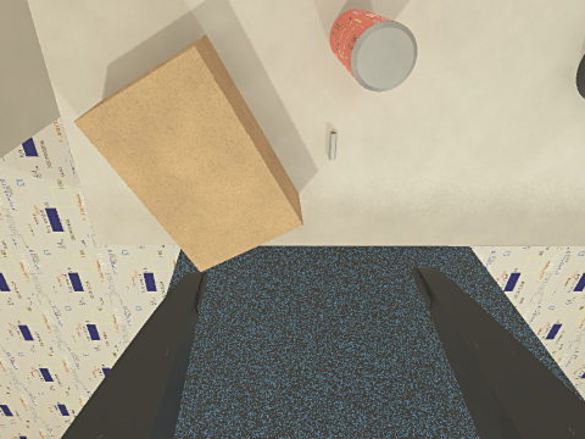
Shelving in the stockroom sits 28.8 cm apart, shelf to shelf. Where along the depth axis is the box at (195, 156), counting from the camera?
~40 cm
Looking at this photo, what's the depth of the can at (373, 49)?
~30.3 cm
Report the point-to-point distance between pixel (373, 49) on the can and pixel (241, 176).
~18.4 cm
